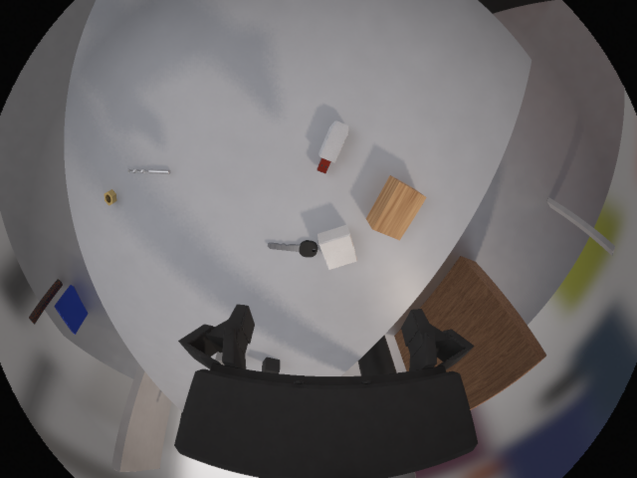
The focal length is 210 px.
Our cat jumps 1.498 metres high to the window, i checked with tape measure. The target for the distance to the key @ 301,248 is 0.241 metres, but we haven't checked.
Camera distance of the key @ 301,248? approximately 0.217 metres
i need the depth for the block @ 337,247 approximately 0.2 metres
